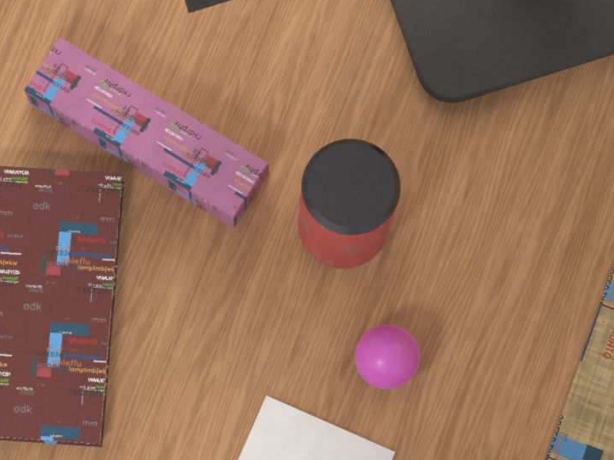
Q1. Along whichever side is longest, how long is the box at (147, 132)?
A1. Around 0.6 feet, longest side.

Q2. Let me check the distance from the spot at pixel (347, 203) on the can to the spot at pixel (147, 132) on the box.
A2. Roughly 0.6 feet.

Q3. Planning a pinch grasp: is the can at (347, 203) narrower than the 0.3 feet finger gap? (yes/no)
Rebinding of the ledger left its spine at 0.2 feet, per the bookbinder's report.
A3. yes

